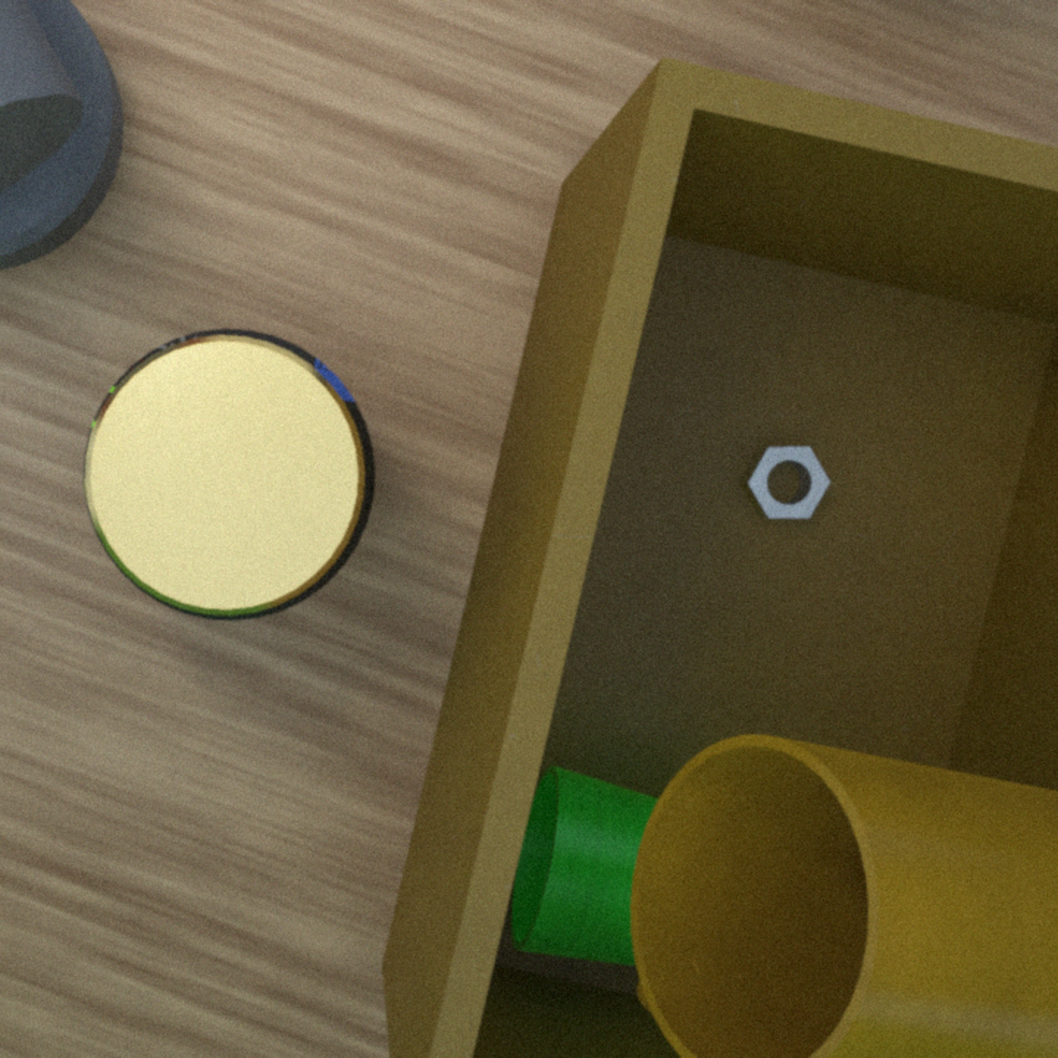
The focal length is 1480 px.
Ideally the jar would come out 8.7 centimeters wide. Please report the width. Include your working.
Distance ≈ 42.9 cm
Endpoints: (100, 538), (357, 410)
Size in the image = √((357 − 100)² + (538 − 410)²) = 287 px
Actual size = distance × size in the image ÷ focal length = 42.9 × 287 ÷ 1480 = 8.3 cm
